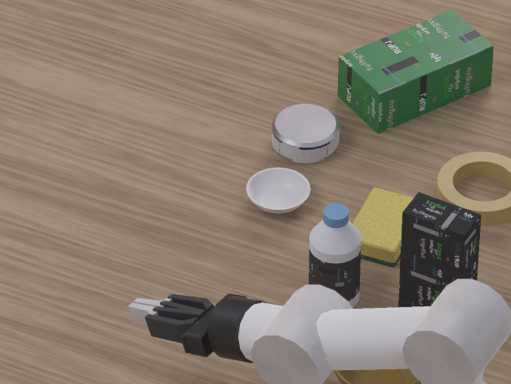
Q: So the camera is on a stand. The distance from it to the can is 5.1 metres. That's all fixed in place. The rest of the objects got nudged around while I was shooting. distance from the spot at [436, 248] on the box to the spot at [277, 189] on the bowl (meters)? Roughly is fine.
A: 0.4
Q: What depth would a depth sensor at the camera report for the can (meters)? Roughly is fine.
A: 5.1
